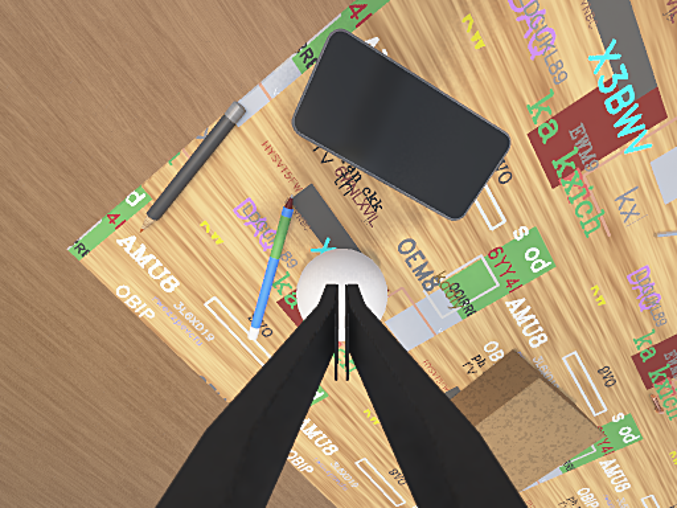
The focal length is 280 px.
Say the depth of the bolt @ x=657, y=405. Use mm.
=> 277 millimeters.
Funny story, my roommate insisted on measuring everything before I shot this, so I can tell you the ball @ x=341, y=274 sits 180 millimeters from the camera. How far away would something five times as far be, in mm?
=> Going by the figure you gave, it's 900 millimeters.
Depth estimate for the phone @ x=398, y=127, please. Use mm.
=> The depth is 198 millimeters.
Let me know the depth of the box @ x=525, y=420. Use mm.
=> That's 239 millimeters.
